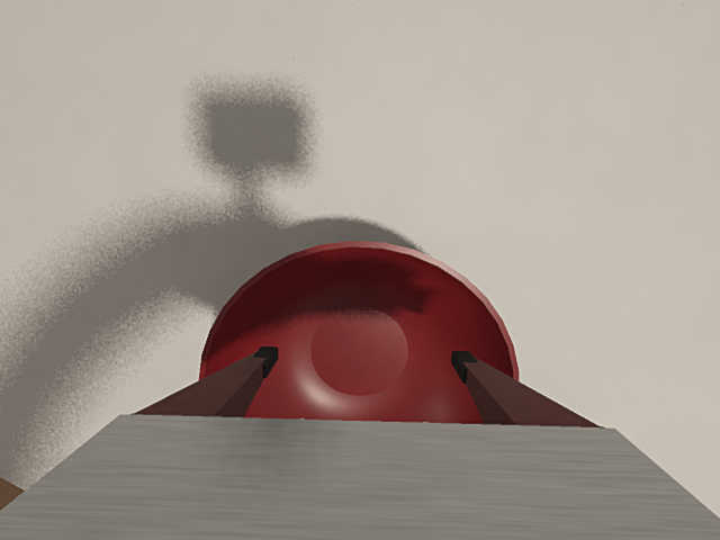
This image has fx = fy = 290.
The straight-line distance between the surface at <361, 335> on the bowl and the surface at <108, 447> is 158 millimetres.
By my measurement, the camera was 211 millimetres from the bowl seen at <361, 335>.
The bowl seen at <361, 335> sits 211 millimetres from the camera.
